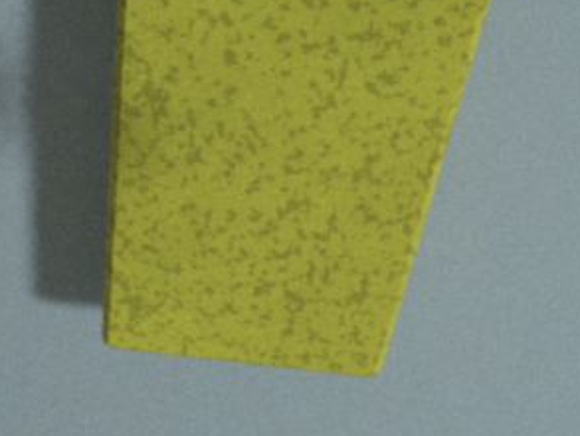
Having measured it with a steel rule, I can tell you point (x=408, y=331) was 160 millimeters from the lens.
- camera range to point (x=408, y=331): 160 millimeters
